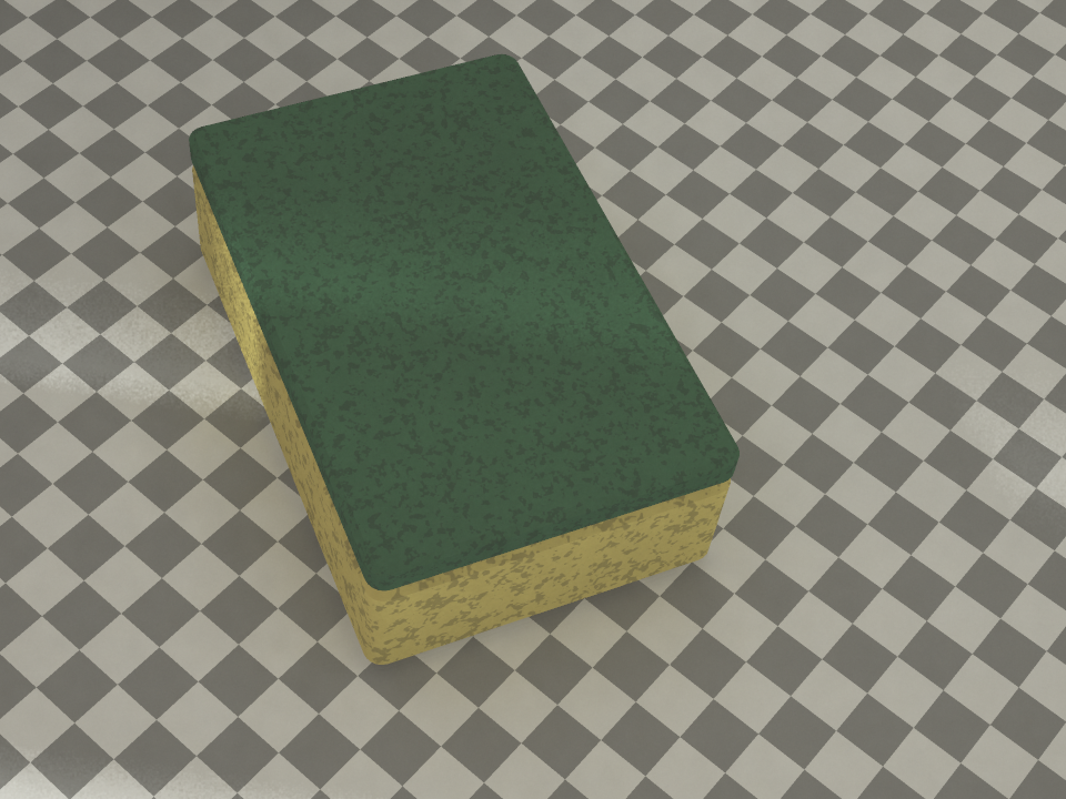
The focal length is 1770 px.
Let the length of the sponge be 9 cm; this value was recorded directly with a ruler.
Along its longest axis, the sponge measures 9 cm.
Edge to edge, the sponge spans 6 cm.
